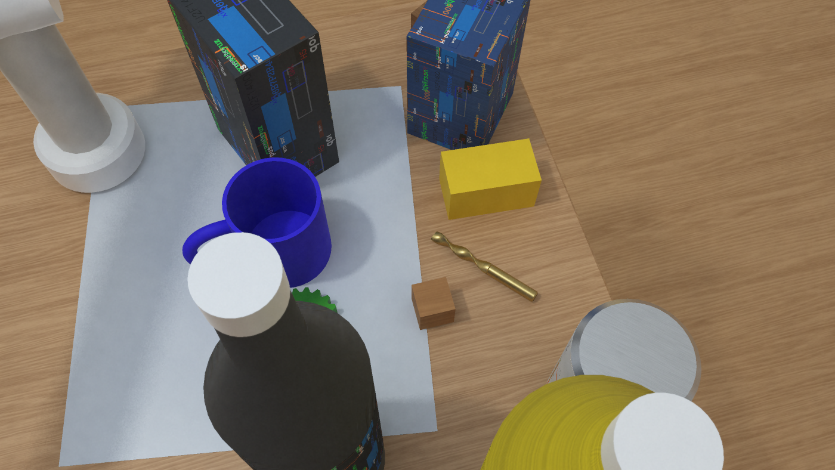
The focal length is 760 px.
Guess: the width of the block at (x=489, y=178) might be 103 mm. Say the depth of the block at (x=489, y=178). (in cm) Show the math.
Actual size ≈ 7.4 cm
Edge pixels: (441, 186), (538, 171)
Apparent size = √((538 - 441)² + (186 - 171)²) = 98 px
Distance = focal length · actual size / apparent size = 760 · 7.4 / 98 = 57.4 cm
